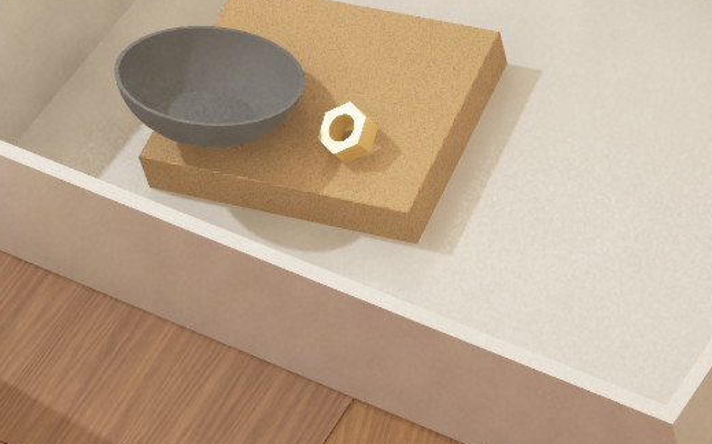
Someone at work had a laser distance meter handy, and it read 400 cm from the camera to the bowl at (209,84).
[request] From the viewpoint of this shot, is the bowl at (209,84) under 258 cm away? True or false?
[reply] false
